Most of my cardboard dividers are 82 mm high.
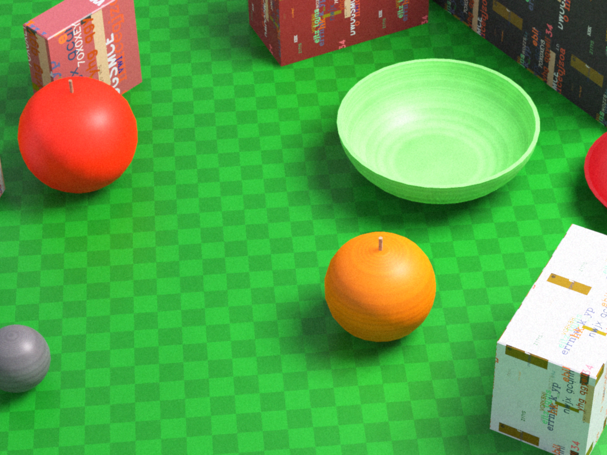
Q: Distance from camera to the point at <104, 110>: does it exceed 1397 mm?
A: no
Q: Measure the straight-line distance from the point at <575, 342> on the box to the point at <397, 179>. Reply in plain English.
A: They're about 215 mm apart.
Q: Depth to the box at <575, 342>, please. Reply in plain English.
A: 1017 mm.
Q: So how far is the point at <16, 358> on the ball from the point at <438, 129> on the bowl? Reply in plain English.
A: Around 376 mm, point to point.
